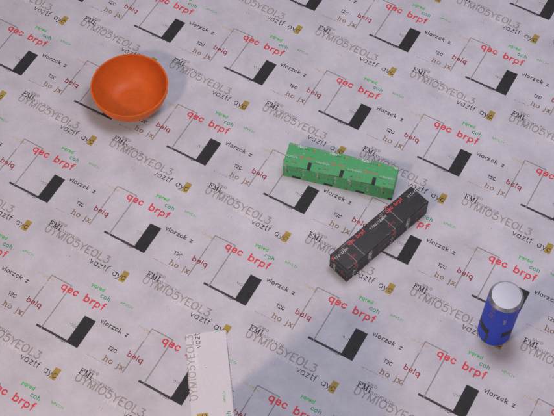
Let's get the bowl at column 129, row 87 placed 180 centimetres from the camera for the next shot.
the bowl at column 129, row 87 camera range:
217 centimetres.
